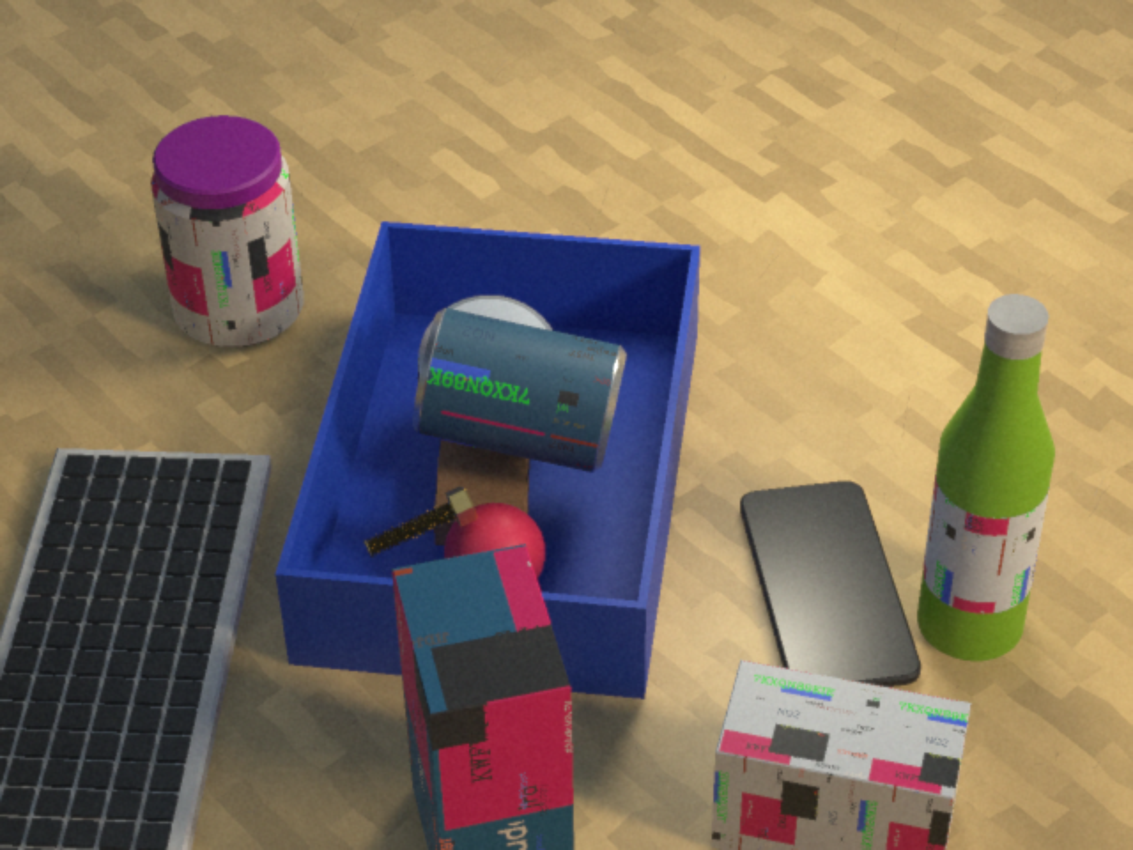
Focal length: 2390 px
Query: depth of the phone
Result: 1.361 metres.
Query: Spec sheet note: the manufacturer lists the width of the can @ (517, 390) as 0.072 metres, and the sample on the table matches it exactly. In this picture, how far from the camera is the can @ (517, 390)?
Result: The depth is 1.331 metres.
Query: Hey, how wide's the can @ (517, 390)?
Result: 0.072 metres wide.
